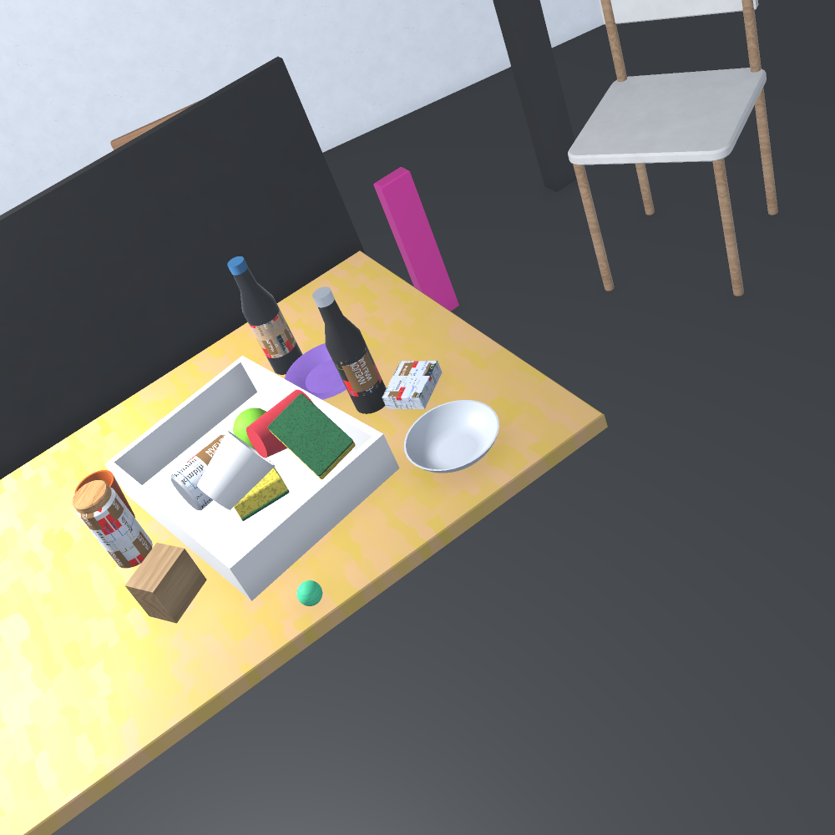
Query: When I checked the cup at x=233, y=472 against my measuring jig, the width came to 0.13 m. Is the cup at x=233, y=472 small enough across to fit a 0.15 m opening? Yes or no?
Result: yes
